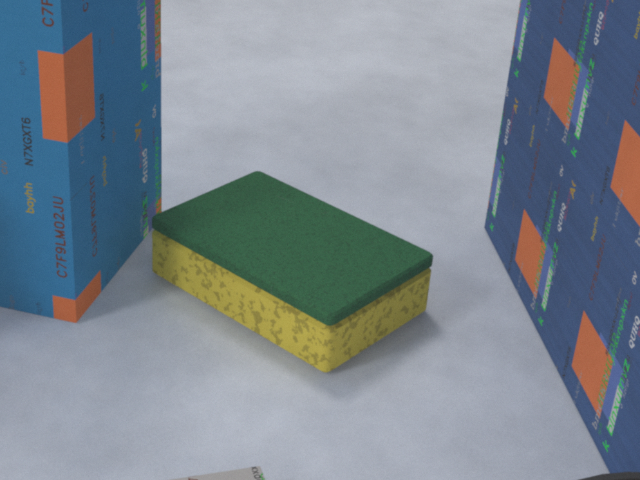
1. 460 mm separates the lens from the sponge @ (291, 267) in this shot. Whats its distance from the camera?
It's 460 mm away.
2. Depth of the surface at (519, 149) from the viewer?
That's 503 mm.
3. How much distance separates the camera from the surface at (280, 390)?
439 mm from the camera.
